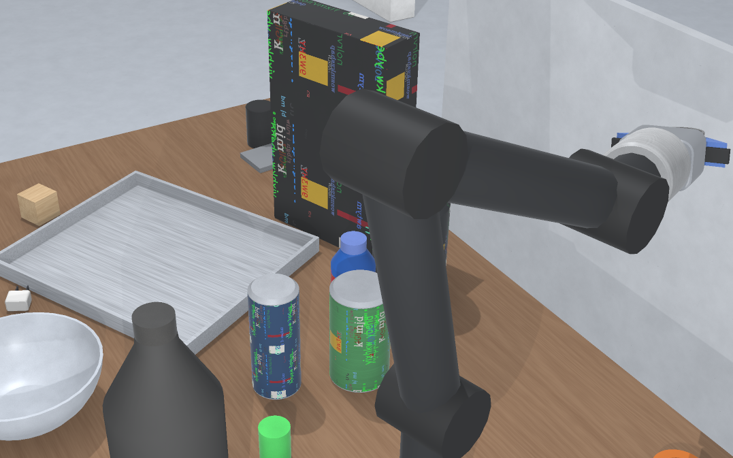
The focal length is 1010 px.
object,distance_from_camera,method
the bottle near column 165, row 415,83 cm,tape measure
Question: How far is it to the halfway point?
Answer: 41.5 cm

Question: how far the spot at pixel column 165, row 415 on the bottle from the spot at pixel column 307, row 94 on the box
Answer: 73.2 cm

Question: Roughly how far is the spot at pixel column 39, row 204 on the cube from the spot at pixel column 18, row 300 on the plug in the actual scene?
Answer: 23.1 cm

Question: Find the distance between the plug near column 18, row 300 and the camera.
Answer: 140.9 cm

